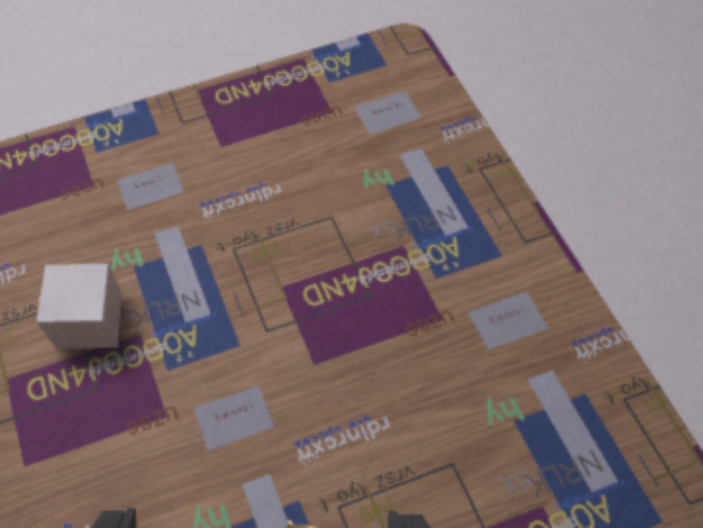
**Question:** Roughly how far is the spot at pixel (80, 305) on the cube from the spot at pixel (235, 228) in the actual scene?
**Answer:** roughly 102 millimeters

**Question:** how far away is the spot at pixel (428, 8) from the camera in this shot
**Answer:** 489 millimeters from the camera.

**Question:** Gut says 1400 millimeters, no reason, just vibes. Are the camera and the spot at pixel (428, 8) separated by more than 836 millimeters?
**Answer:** no

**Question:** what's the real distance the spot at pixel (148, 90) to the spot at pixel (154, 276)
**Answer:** My estimate is 136 millimeters.

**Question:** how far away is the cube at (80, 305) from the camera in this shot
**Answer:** The camera is 321 millimeters from the cube at (80, 305).

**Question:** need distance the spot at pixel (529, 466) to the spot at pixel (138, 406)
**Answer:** Around 190 millimeters.

